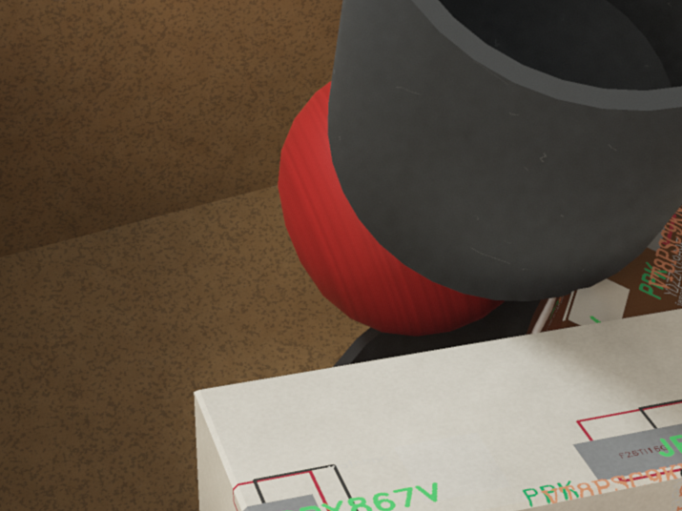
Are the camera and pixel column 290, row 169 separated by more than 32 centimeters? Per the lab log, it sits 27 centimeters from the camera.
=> no
